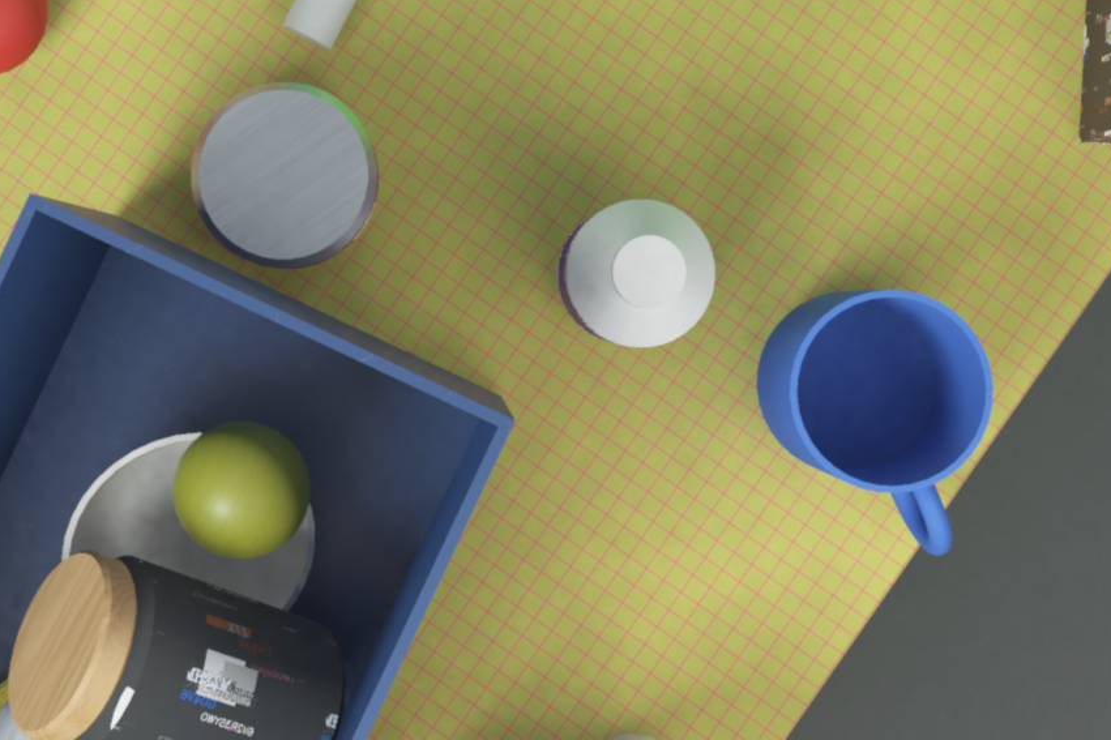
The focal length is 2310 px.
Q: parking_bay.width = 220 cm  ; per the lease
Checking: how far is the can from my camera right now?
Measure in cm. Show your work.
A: True span ≈ 8.5 cm
Edge pixels: (191, 175), (377, 175)
Span in the image = 377 - 191 = 186 px
Distance = focal length * true span / span in the image = 2310 * 8.5 / 186 = 105.6 cm
